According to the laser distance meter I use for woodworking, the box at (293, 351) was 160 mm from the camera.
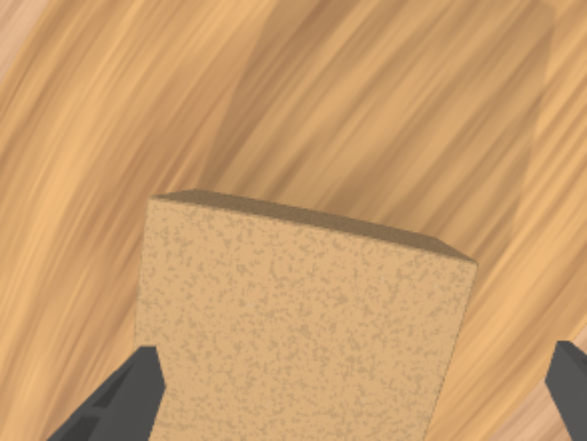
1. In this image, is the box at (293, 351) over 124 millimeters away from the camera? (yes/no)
yes
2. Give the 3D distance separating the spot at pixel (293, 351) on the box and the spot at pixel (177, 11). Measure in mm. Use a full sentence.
The Euclidean distance from the spot at pixel (293, 351) on the box to the spot at pixel (177, 11) measures 171 millimeters.
